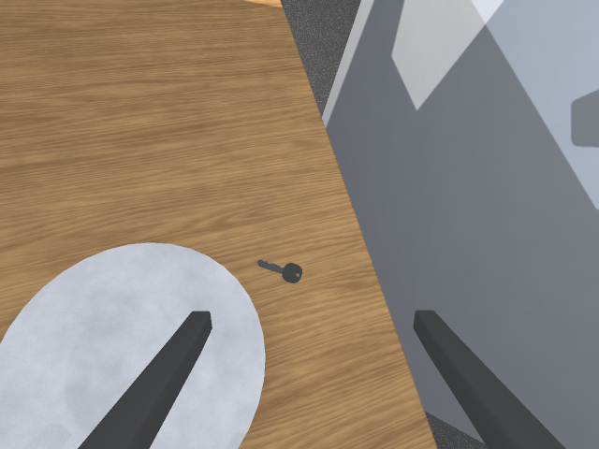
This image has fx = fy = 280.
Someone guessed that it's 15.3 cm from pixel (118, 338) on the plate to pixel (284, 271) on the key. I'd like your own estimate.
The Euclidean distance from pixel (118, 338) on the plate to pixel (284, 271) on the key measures 15.5 cm.
